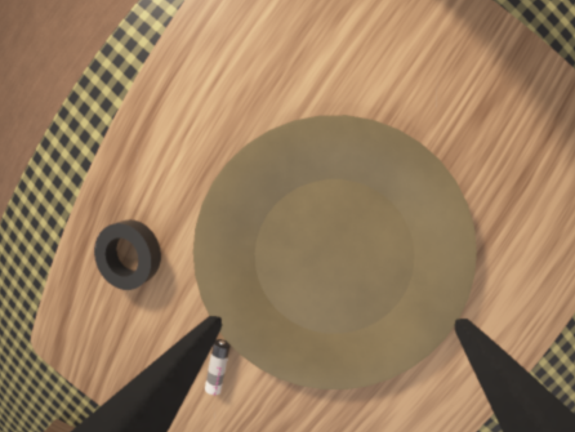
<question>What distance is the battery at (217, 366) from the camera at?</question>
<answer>The z-distance from the camera to the battery at (217, 366) is 30.5 centimetres.</answer>
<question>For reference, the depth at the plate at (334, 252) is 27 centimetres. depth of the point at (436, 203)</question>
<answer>The distance between the lens and the point at (436, 203) is 24.8 centimetres.</answer>
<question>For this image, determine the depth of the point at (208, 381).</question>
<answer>Seen from the camera, the point at (208, 381) lies at a depth of 29 centimetres.</answer>
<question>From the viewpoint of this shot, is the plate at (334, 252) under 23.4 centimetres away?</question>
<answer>nope</answer>
